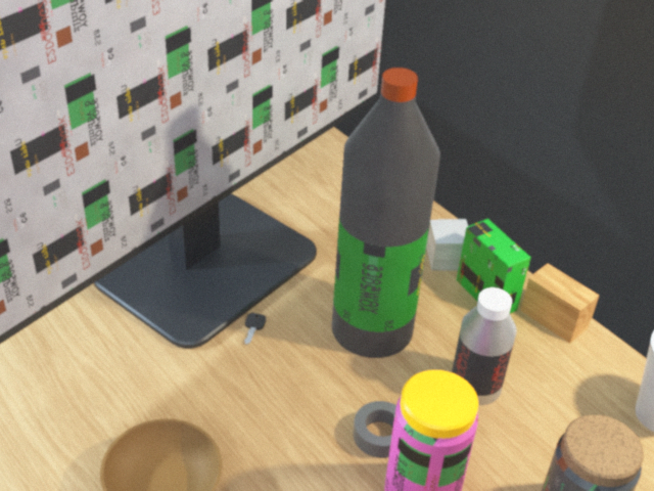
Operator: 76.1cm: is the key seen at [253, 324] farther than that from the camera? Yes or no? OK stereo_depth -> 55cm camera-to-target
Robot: No
